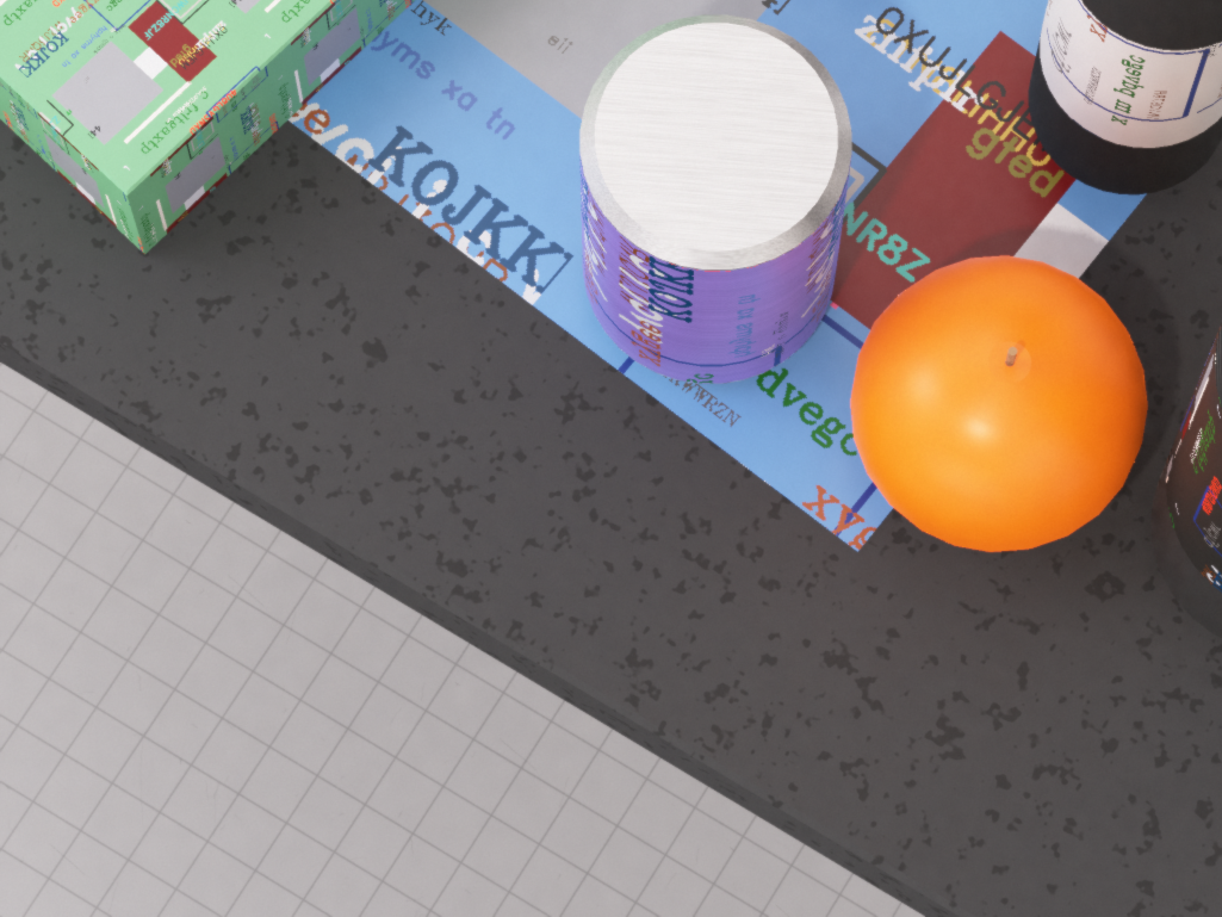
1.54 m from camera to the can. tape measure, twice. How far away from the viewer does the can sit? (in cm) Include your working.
Depth = 154.0 cm (your figure)
Answer: 154.0 cm
